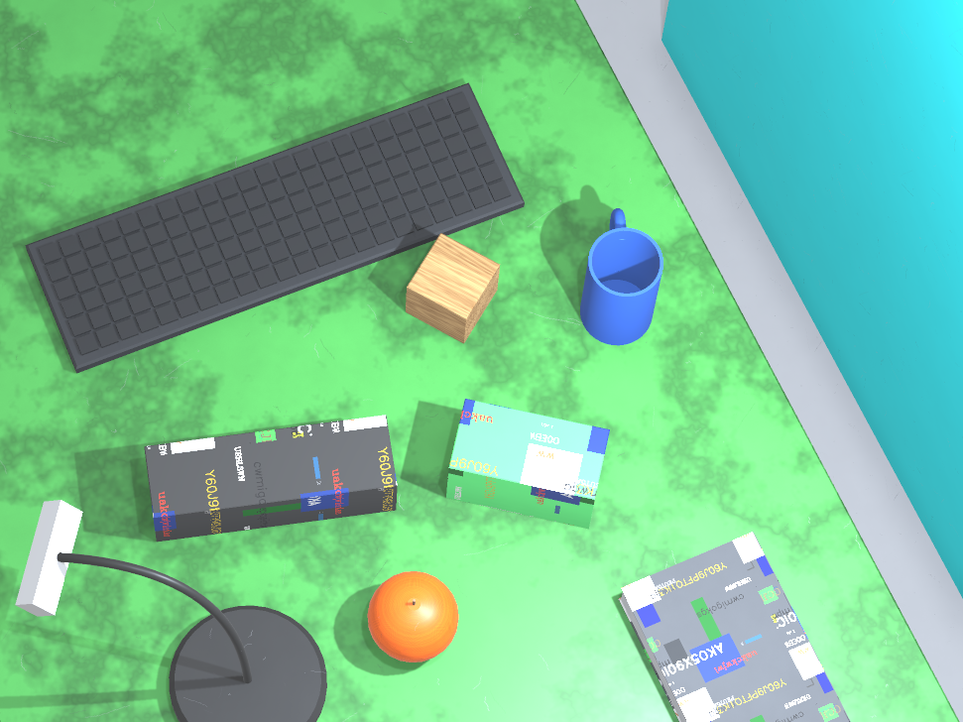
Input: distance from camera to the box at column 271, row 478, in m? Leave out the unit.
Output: 3.11
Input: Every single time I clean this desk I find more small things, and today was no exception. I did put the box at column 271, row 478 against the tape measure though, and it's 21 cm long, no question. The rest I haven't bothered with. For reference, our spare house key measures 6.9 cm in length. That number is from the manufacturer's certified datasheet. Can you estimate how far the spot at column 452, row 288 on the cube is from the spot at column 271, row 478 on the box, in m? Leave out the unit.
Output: 0.24
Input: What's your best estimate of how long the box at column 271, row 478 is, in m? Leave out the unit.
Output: 0.21
